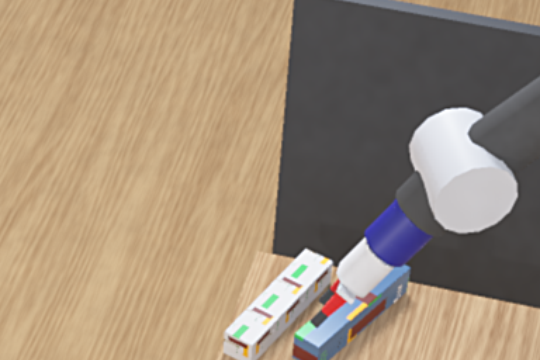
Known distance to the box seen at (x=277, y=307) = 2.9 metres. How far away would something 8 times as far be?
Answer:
23.2 metres.
